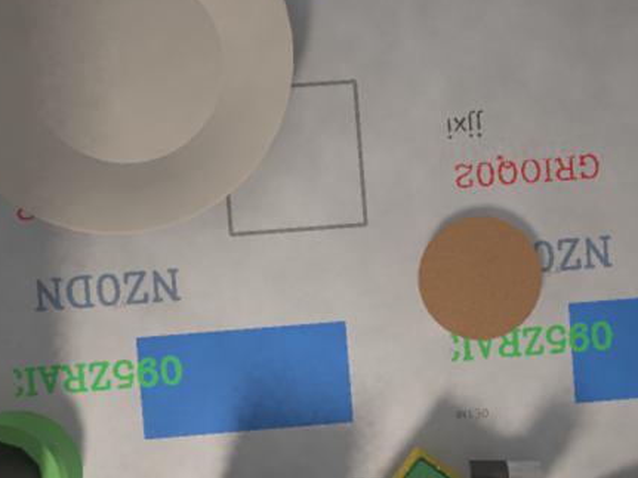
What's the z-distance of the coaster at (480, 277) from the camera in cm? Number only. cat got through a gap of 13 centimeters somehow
33.3
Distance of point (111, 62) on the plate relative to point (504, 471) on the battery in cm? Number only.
38.8
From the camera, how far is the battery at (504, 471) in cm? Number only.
31.7
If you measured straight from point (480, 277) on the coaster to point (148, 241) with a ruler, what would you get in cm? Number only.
23.3
